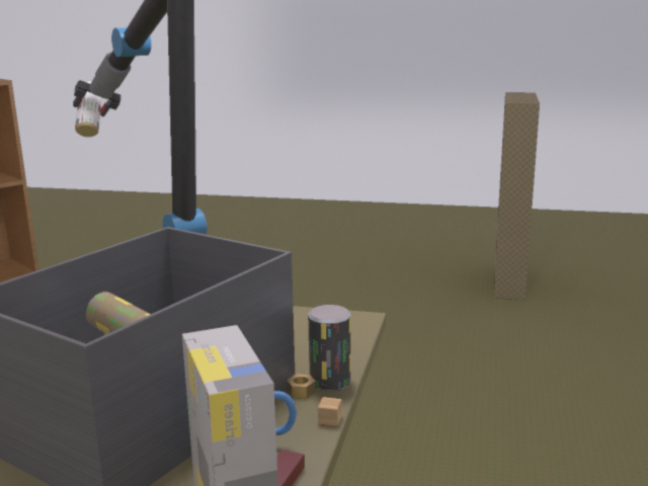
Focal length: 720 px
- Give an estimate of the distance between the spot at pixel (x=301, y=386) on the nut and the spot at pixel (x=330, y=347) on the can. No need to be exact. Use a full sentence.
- Measured point to point, the spot at pixel (x=301, y=386) on the nut and the spot at pixel (x=330, y=347) on the can are 7 centimetres apart.
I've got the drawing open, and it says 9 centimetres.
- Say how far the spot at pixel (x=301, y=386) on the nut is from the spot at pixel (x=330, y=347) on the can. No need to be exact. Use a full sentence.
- Measured point to point, the spot at pixel (x=301, y=386) on the nut and the spot at pixel (x=330, y=347) on the can are 9 centimetres apart.
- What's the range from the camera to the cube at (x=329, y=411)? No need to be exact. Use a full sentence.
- The z-distance from the camera to the cube at (x=329, y=411) is 124 centimetres.
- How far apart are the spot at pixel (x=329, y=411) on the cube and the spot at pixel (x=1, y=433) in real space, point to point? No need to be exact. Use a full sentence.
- Measured point to point, the spot at pixel (x=329, y=411) on the cube and the spot at pixel (x=1, y=433) are 53 centimetres apart.
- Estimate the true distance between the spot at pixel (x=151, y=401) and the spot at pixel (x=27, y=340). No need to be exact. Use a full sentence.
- The 3D distance between the spot at pixel (x=151, y=401) and the spot at pixel (x=27, y=340) comes to 20 centimetres.
